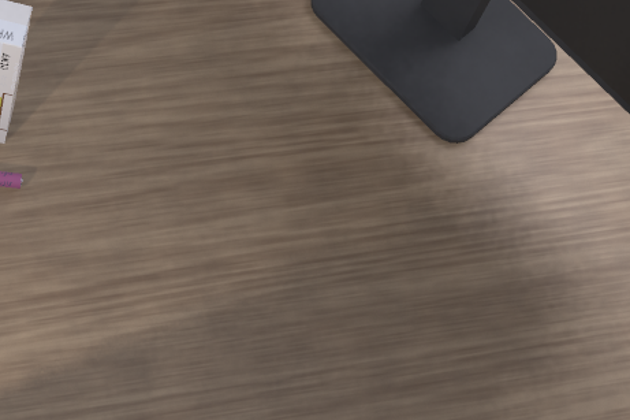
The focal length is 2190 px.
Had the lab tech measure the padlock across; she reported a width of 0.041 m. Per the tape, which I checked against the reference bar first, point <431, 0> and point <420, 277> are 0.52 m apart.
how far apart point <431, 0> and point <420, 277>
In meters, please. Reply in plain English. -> The segment joining point <431, 0> and point <420, 277> has a length of 0.52 m.
